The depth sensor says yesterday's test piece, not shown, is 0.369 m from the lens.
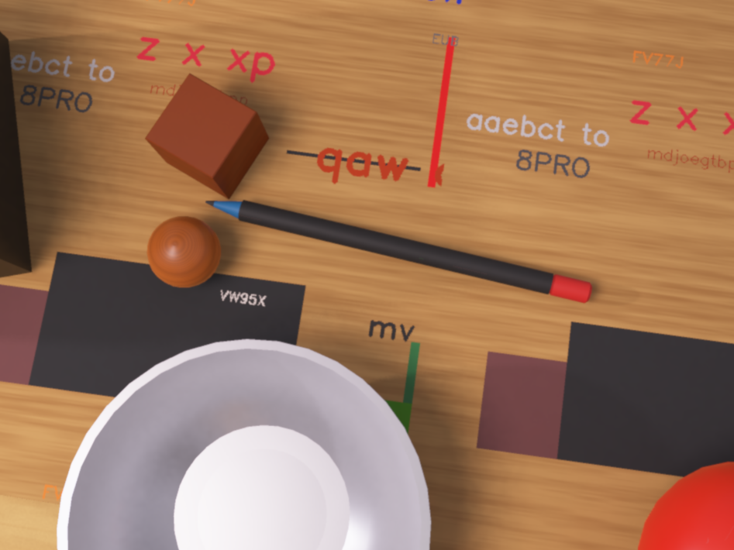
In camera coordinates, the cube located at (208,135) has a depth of 0.302 m.
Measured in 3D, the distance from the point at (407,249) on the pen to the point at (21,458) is 0.16 m.
